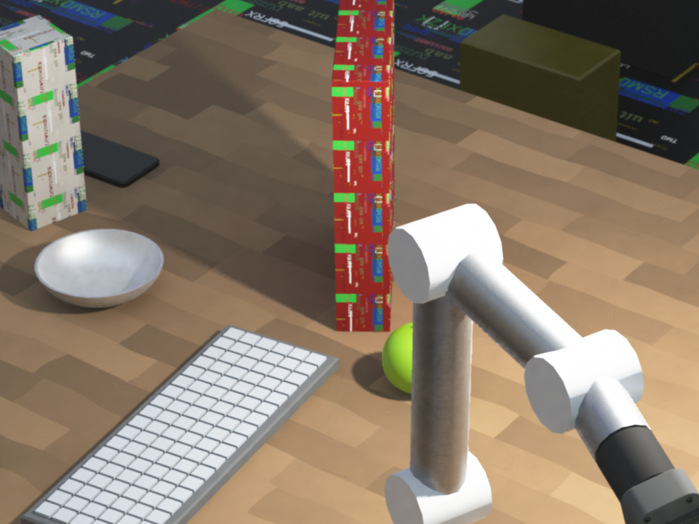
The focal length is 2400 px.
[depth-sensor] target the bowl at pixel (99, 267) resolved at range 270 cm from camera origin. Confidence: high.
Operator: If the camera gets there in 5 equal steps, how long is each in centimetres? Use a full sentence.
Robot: That would be 54 cm.
